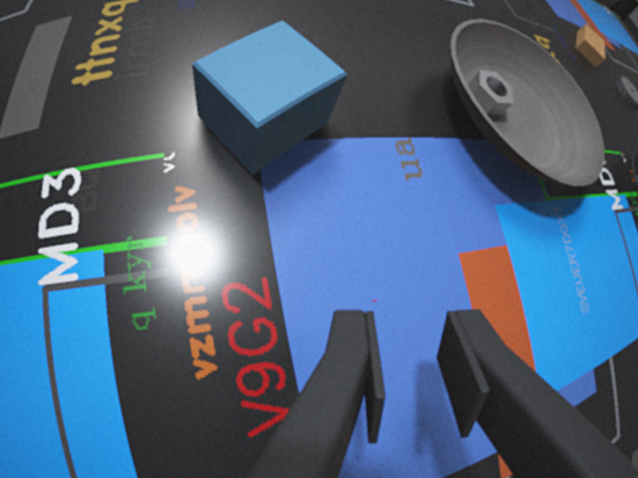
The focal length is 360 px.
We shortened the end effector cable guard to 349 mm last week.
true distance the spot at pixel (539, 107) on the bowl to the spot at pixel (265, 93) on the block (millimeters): 208
